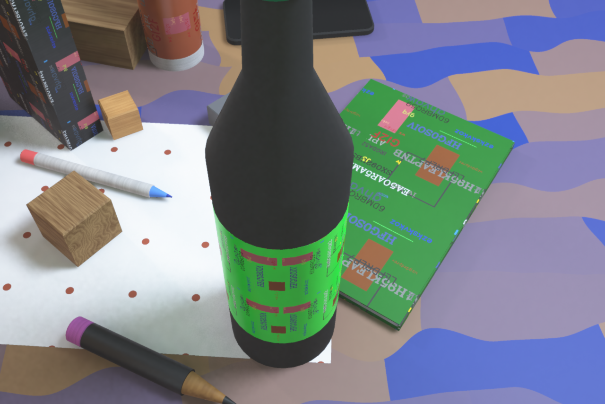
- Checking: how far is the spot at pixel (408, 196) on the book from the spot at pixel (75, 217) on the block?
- ~26.3 centimeters.
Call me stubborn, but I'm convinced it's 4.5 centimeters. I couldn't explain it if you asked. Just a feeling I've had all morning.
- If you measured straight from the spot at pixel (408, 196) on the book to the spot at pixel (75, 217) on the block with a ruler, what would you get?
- ~26.3 centimeters.
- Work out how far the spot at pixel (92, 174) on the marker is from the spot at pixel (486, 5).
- ~45.8 centimeters.
